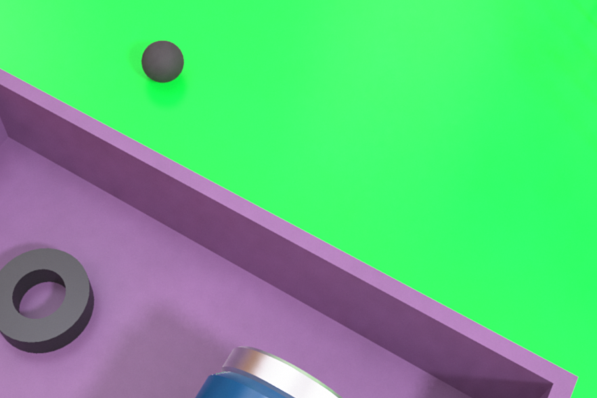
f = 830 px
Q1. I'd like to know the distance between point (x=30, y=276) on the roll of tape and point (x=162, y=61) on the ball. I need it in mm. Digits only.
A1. 178

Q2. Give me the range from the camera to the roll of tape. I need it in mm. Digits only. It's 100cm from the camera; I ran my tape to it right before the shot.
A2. 1000

